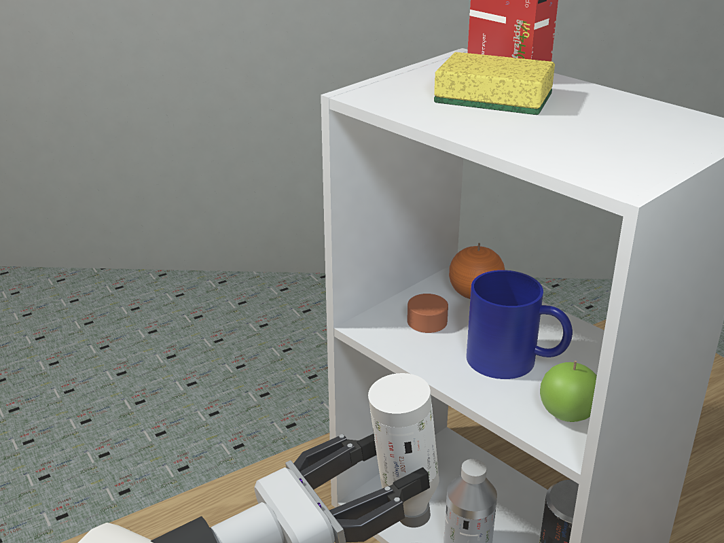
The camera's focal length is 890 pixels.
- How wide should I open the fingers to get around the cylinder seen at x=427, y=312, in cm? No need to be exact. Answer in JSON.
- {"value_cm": 5}
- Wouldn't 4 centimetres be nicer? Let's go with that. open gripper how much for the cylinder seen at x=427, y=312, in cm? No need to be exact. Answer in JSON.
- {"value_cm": 5}
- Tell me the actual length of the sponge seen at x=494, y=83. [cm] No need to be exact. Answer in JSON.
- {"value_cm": 12}
